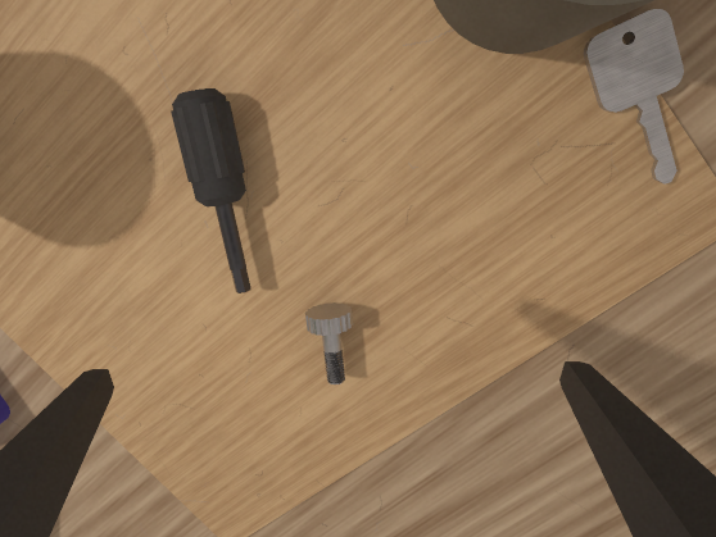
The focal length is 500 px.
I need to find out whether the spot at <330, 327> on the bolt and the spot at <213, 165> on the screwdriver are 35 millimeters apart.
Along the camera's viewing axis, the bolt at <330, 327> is 197 millimeters out.
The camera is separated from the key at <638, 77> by 178 millimeters.
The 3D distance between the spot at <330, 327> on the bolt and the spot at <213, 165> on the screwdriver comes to 75 millimeters.
